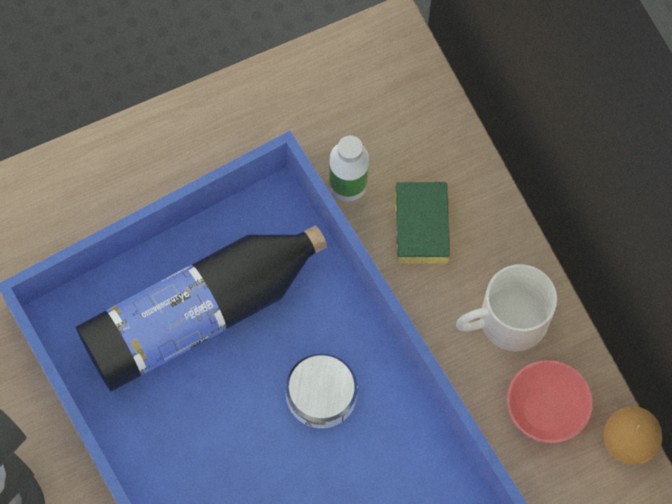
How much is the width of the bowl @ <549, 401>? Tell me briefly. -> Around 0.1 meters, I'd say.
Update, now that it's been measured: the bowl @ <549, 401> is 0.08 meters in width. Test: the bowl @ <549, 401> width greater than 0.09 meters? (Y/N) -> N
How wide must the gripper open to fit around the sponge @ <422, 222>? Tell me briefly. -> 0.05 meters wide.
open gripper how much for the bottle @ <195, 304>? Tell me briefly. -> 0.07 meters wide.
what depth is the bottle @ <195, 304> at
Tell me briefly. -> 1.73 meters.
